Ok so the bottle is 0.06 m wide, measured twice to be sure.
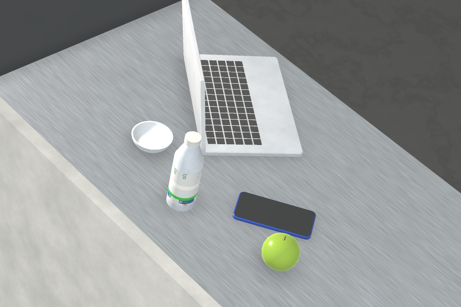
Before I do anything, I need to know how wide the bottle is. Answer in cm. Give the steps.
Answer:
Physical size = 6.0 cm (as stated)
So the width is 6.0 cm.
